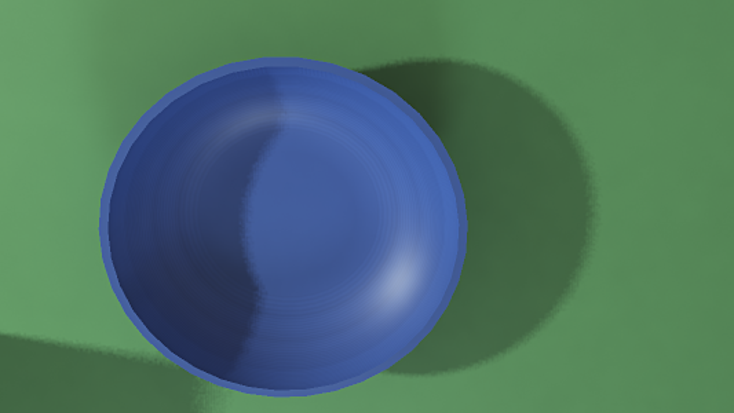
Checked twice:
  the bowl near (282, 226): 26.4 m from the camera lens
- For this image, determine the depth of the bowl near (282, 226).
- I think there's been a mix-up: it looks like 26.4 cm, not 26.4 m.
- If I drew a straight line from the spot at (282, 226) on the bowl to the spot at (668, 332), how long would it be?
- 16.8 cm
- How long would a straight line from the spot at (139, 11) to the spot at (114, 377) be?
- 14.7 cm
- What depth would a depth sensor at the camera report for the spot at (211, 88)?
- 22.7 cm
